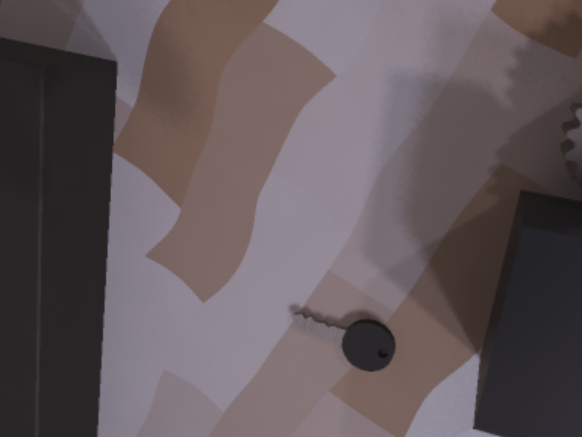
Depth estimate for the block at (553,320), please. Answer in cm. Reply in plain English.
Around 16.9 cm.
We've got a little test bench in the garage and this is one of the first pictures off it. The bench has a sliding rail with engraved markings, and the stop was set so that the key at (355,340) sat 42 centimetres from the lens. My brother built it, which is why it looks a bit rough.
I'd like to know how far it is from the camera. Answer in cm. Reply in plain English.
The depth is 42 cm.
